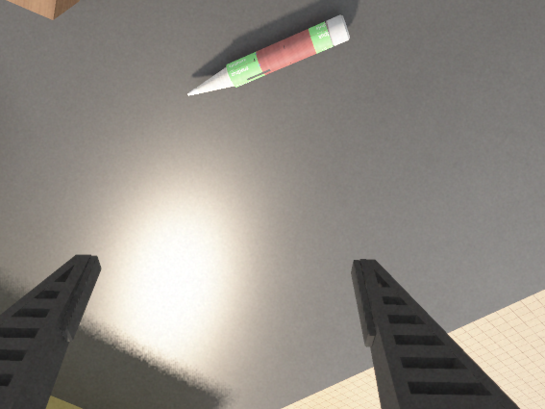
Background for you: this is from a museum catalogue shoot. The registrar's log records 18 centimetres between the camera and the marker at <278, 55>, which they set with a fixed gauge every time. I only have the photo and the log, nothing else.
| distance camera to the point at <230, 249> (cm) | 27 |
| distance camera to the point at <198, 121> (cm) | 21 |
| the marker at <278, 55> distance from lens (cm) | 18 |
